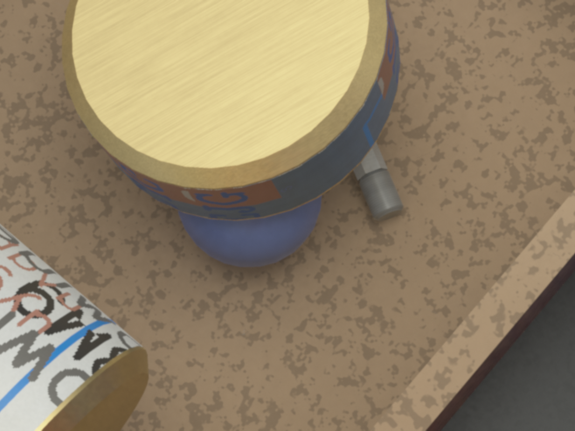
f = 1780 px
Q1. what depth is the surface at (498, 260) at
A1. 20 inches

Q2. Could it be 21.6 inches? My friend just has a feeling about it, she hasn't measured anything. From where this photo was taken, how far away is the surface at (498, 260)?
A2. 20 inches

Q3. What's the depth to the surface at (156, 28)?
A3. 17.8 inches

